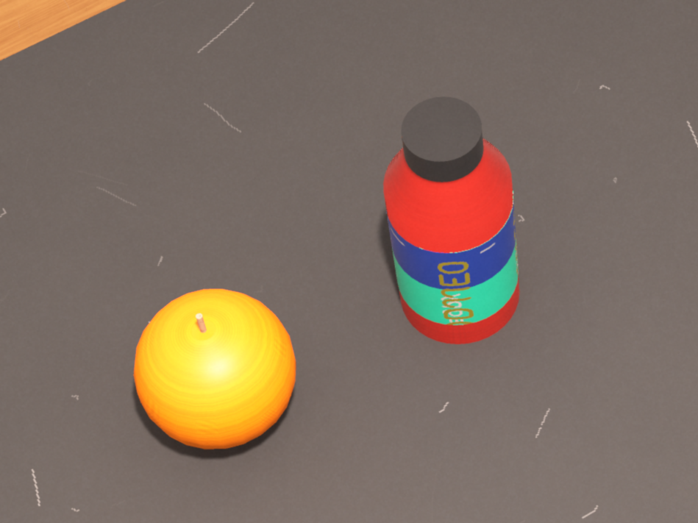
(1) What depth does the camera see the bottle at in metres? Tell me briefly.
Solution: Measured from the camera, the bottle is 0.811 metres away.
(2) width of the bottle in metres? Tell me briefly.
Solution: The physical width of the bottle comes out to 0.048 metres.
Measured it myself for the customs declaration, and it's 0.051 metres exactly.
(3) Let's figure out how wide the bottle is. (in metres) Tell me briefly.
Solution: The bottle has a width of 0.051 metres.
